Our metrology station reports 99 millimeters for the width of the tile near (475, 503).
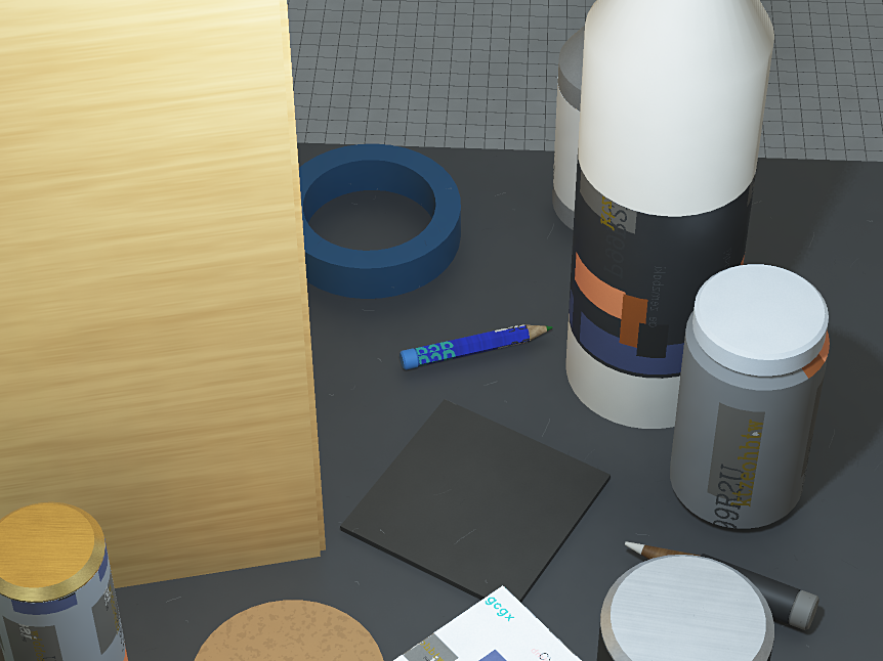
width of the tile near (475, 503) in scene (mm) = 99
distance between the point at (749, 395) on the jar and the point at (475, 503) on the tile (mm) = 162
